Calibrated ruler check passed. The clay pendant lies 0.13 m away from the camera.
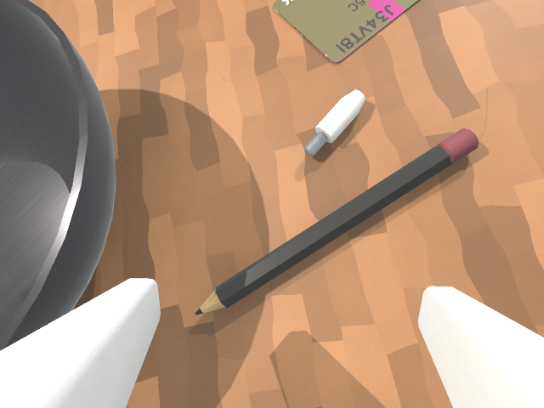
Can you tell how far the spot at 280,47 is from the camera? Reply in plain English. The depth is 0.186 m.
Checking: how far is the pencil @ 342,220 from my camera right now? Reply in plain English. Looks like 0.144 m.
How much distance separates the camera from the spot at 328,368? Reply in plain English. Depth: 0.137 m.
